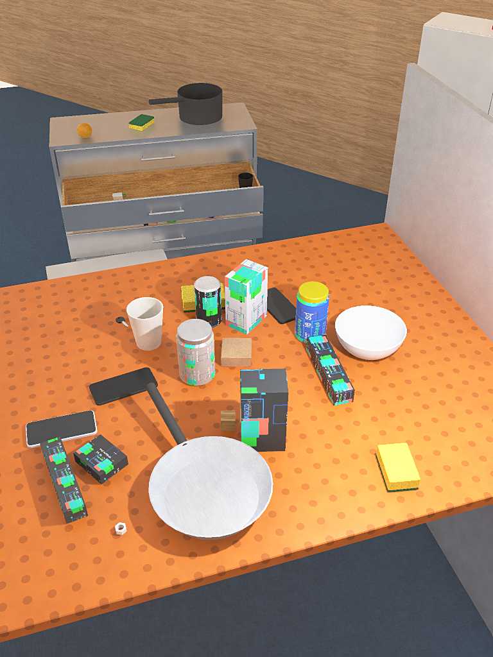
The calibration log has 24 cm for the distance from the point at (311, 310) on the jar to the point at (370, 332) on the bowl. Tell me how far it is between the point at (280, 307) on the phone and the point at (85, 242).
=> 179 cm.
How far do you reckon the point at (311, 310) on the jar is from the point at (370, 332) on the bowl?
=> 24 cm.
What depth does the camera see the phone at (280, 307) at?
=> 233 cm.
